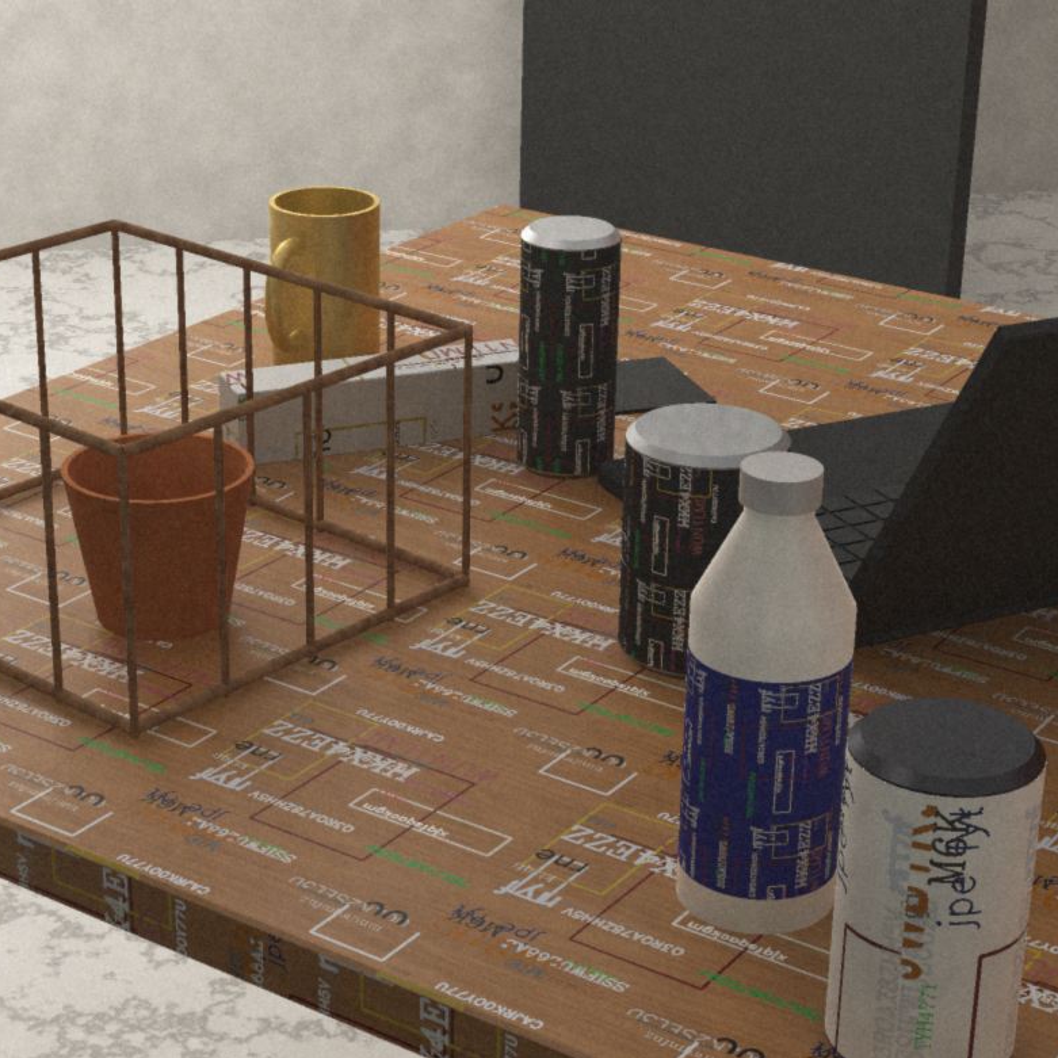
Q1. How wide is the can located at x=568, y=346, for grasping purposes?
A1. 52 mm

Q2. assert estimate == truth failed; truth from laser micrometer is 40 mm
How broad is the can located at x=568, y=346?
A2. 40 mm

